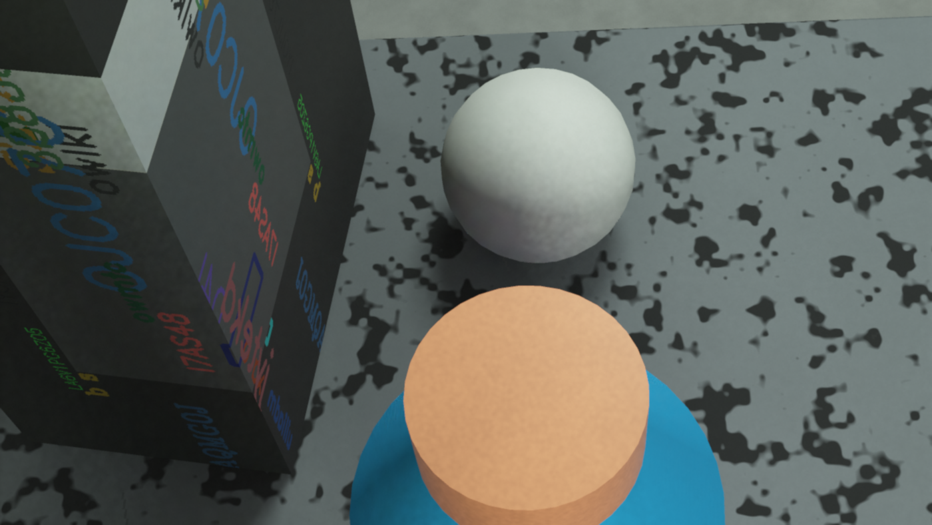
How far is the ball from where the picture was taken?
29.7 centimeters
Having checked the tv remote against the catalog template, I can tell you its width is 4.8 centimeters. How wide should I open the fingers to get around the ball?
4.1 centimeters
